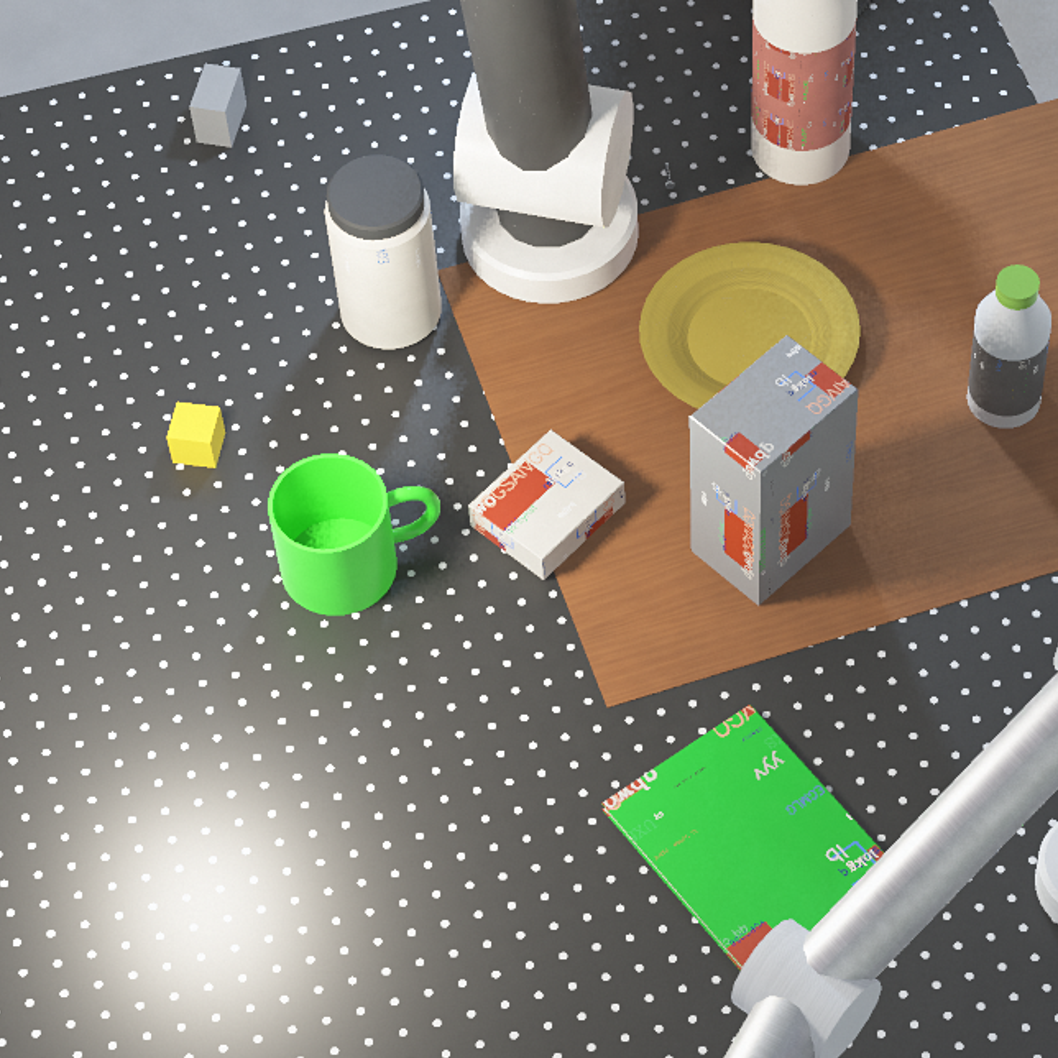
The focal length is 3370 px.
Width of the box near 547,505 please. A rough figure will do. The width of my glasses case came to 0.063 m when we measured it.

0.1 m

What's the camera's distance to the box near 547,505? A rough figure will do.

2.4 m

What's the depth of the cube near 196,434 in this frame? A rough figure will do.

2.4 m

